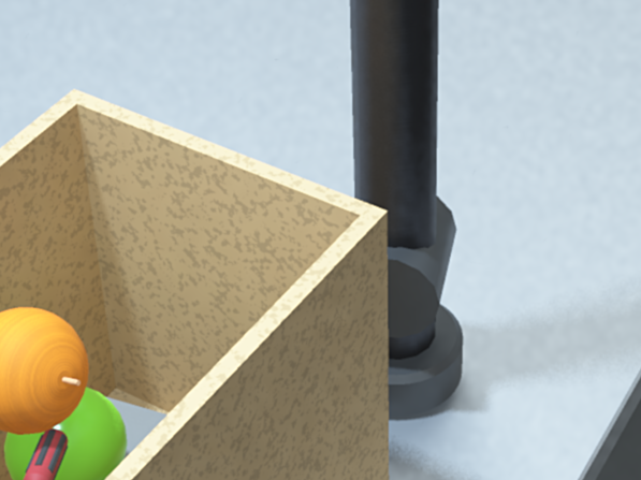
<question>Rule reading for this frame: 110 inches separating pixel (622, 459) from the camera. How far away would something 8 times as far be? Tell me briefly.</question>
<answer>That would be 880 inches.</answer>
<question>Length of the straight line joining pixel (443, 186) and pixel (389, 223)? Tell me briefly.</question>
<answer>Straight line: 12.4 inches.</answer>
